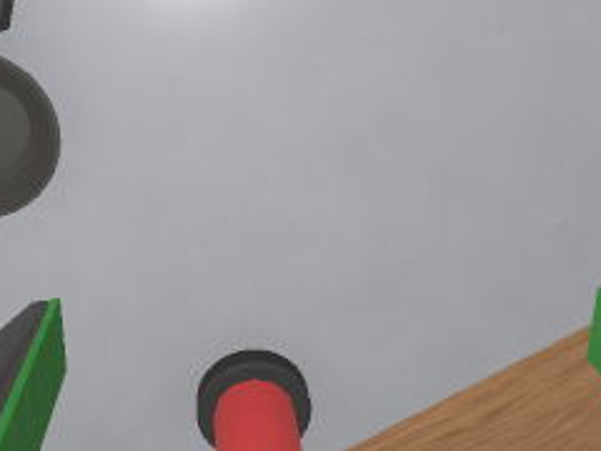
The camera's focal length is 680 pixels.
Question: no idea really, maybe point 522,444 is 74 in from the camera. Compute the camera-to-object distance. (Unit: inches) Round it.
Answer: 66

